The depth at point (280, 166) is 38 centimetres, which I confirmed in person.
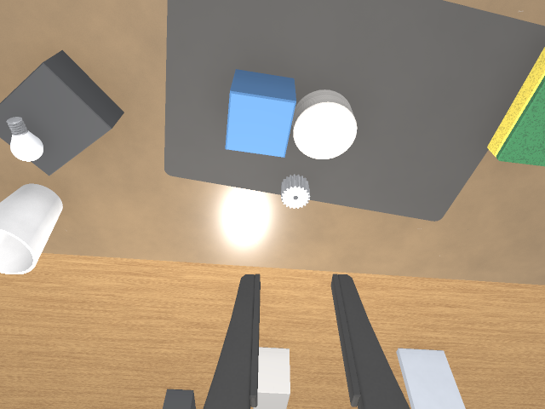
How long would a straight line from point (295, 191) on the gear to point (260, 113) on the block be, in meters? 0.11
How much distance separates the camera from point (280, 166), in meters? 0.38
